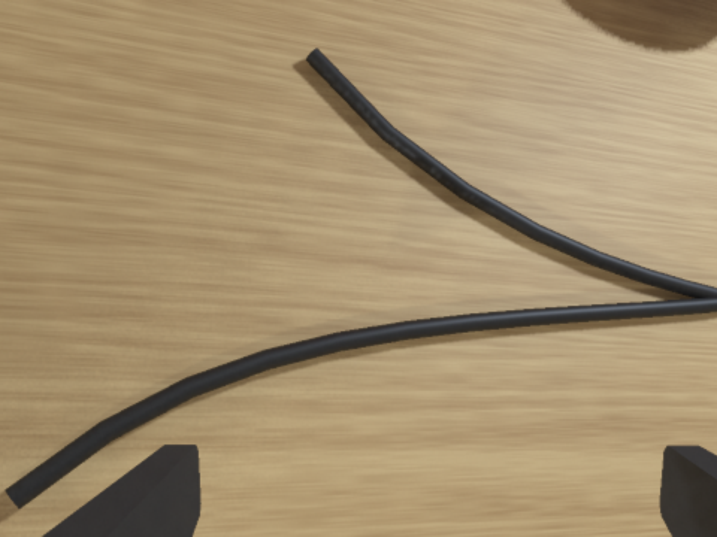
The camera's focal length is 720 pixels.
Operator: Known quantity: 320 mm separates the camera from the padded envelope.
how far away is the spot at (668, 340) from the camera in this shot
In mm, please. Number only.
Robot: 288
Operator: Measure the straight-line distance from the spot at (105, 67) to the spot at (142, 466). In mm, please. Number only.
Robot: 160
